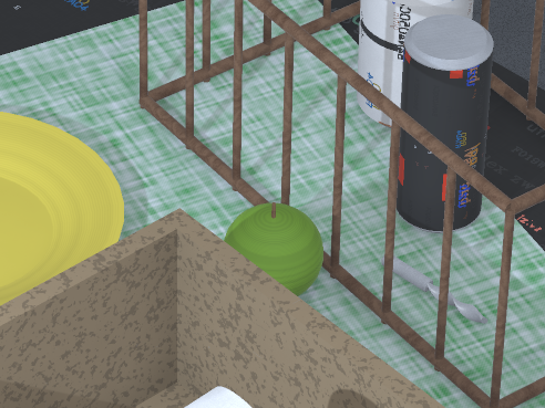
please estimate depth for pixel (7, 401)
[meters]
It's about 1.83 m away.

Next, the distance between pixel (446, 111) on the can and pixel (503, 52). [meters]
Roughly 1.79 m.

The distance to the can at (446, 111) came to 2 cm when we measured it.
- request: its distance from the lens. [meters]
2 cm can't be right. It looks like about 1.98 m.

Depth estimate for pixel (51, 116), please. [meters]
Around 2.13 m.

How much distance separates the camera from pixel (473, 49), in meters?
Somewhere near 1.97 m.

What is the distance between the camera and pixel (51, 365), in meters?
Roughly 1.84 m.

